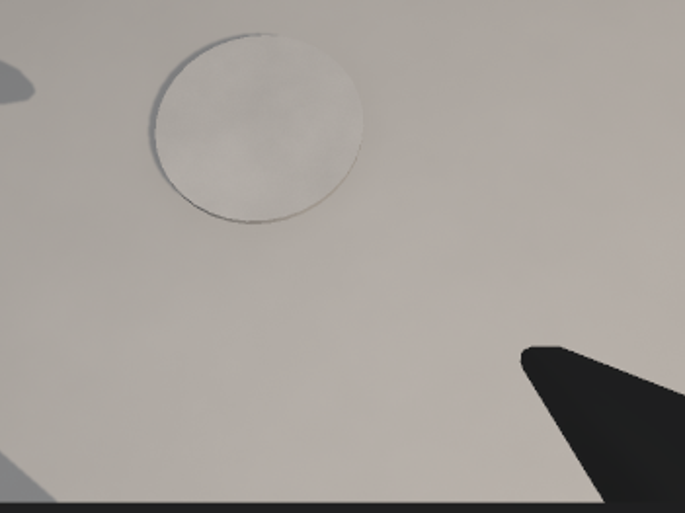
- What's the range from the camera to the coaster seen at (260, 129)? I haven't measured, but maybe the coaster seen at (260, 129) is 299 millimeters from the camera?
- Along the camera's viewing axis, the coaster seen at (260, 129) is 290 millimeters out.
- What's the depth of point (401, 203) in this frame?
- Point (401, 203) has a depth from the camera of 285 millimeters.
